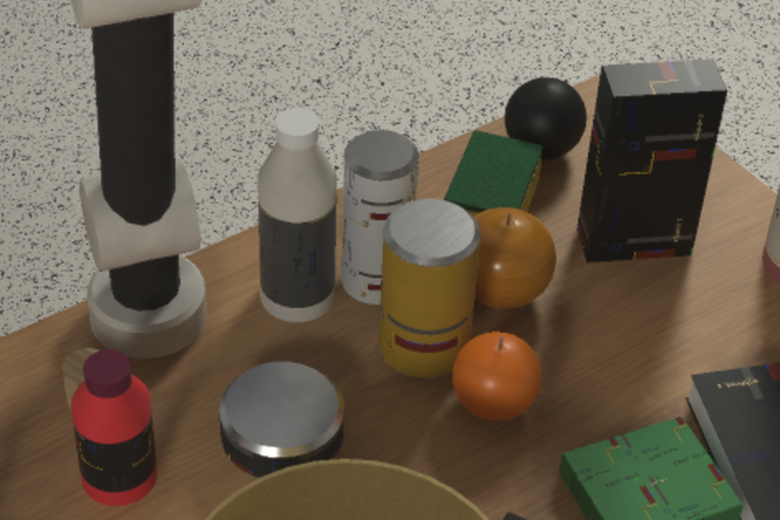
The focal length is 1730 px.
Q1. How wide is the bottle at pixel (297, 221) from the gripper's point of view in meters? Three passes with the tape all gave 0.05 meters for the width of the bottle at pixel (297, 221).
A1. 0.05

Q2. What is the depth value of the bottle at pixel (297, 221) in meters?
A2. 1.13

